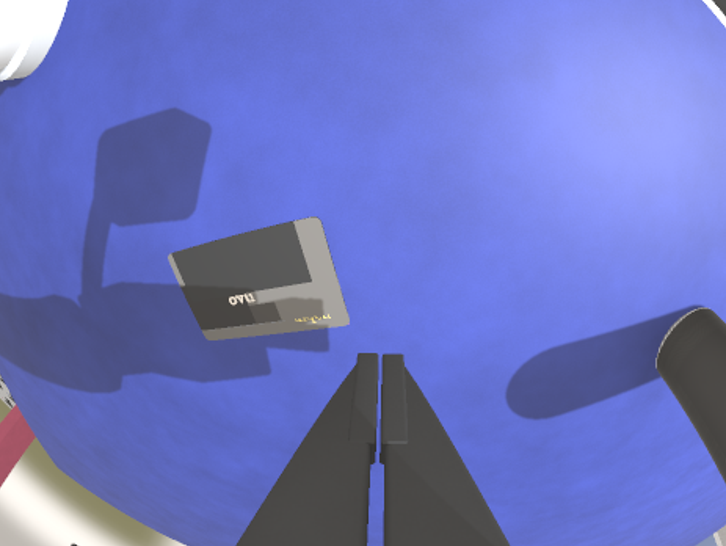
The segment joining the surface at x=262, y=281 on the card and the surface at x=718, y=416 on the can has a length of 229 mm.
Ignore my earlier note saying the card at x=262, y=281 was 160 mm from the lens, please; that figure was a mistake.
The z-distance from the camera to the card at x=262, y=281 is 153 mm.
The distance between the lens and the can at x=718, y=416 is 81 mm.
